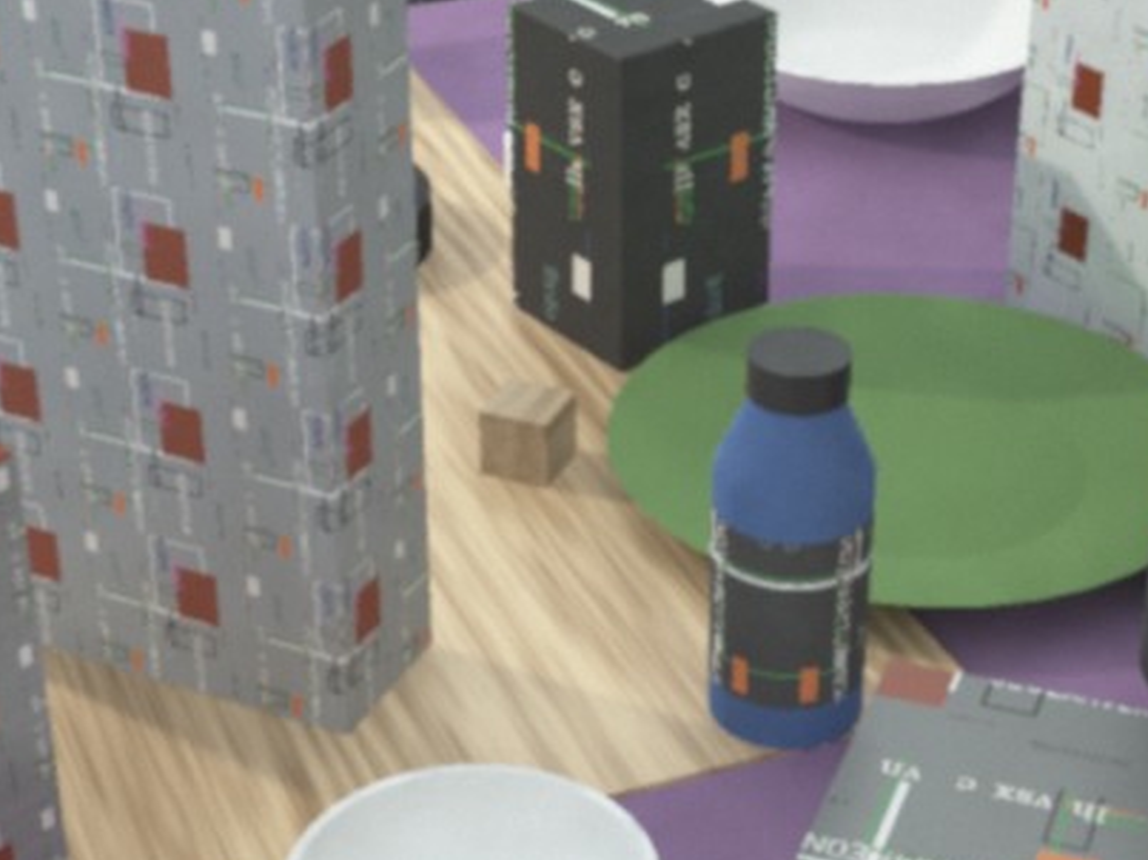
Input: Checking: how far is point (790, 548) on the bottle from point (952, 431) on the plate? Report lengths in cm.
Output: 20.6
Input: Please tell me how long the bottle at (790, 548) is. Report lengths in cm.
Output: 12.8
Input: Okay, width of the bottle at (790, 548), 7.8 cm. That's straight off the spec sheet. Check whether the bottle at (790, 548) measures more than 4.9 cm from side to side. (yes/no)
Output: yes
